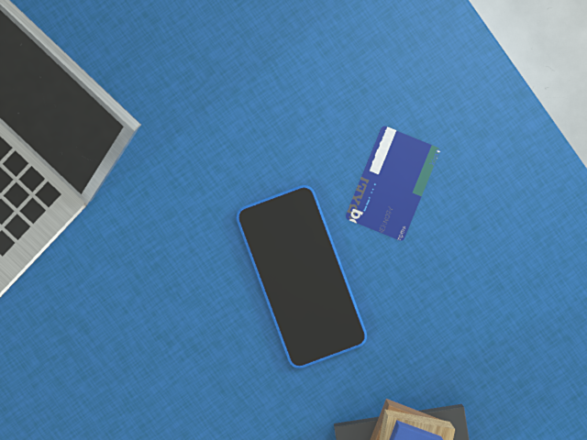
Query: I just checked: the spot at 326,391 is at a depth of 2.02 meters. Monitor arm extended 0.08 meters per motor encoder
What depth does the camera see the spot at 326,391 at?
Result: 2.02 meters
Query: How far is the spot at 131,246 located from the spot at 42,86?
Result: 0.22 meters
